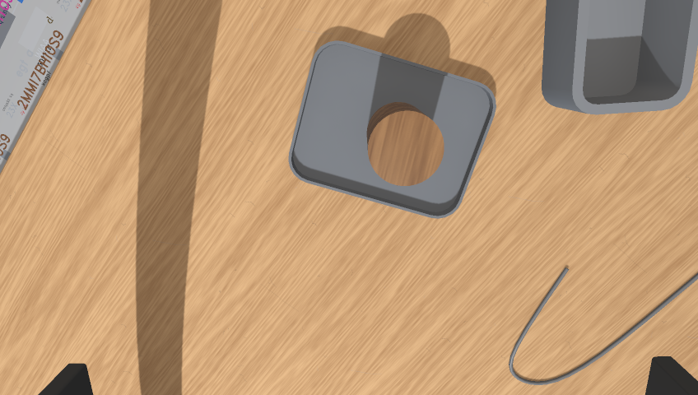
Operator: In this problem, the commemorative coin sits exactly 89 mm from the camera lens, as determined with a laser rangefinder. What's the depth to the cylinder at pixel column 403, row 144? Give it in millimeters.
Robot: It's about 305 mm away.
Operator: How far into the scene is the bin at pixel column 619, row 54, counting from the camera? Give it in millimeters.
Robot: It's roughly 354 mm from the lens.
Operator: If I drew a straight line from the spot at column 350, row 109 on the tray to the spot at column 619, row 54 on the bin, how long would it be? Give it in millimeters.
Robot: Estimated: 221 mm.
